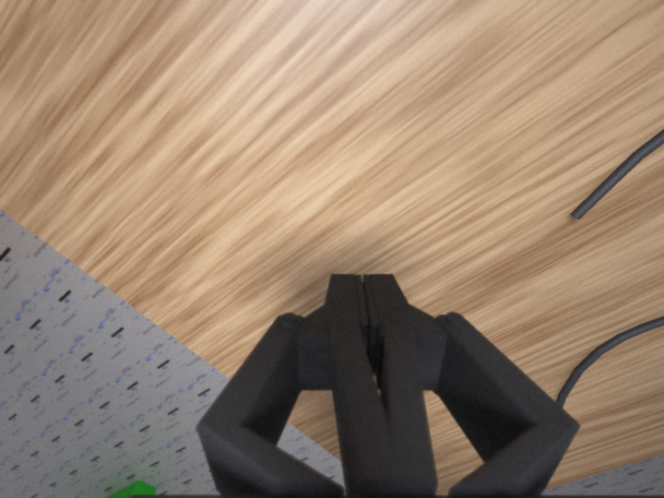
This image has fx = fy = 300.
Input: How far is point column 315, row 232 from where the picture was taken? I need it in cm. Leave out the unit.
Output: 17
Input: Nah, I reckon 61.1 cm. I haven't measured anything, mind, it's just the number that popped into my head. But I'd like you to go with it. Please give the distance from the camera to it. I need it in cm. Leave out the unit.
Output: 17
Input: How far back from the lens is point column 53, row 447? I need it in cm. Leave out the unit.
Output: 175.2
